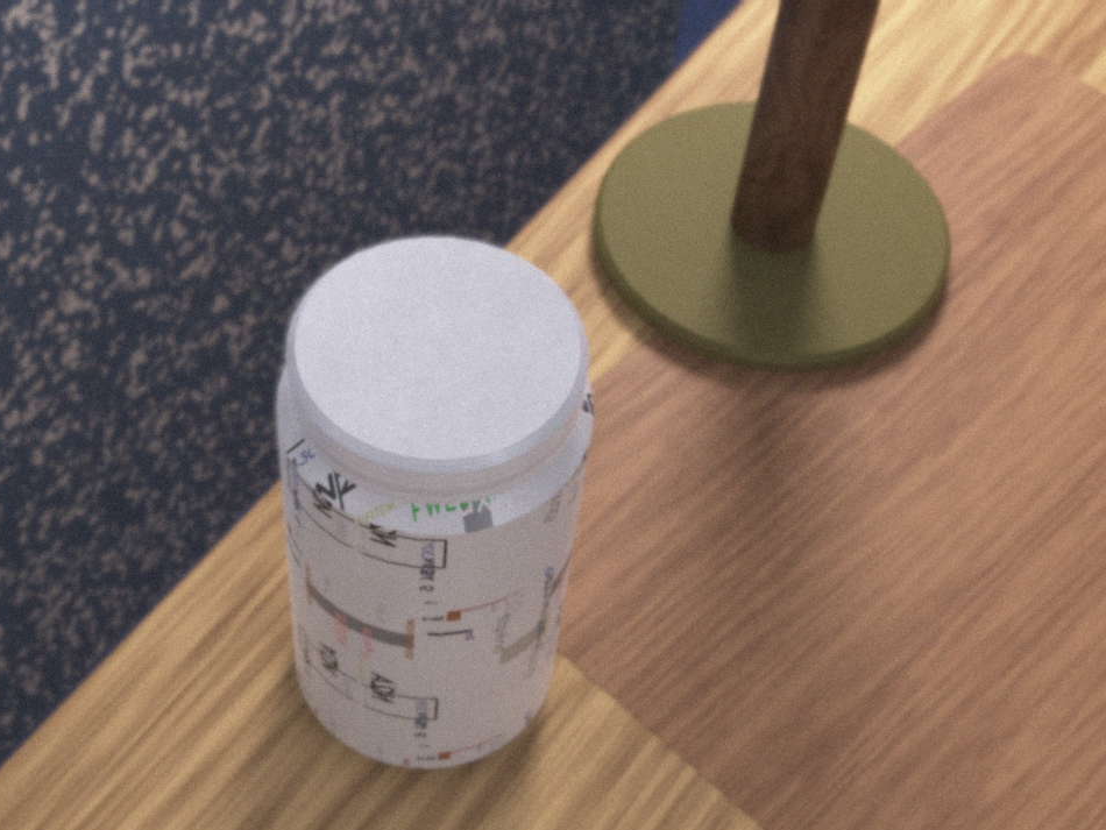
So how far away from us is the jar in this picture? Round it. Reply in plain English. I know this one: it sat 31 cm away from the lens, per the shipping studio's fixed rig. According to the information above, 31 cm.
